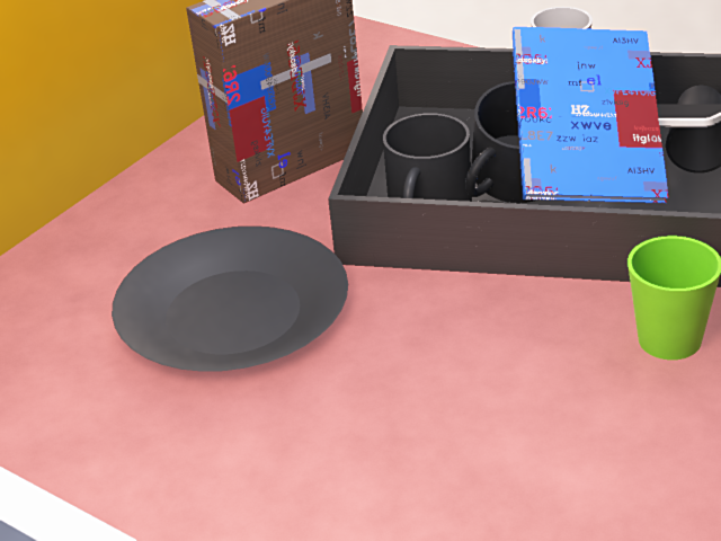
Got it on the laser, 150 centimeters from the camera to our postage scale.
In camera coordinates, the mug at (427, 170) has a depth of 134.8 centimeters.
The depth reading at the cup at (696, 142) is 145.2 centimeters.
